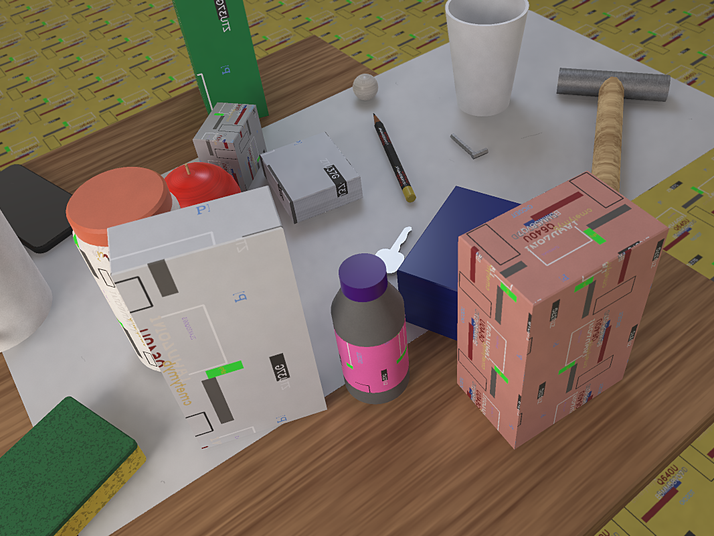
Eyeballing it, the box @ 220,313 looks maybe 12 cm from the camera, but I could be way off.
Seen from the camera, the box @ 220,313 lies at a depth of 40 cm.
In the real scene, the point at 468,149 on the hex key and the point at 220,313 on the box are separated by 37 cm, point to point.
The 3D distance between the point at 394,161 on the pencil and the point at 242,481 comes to 34 cm.
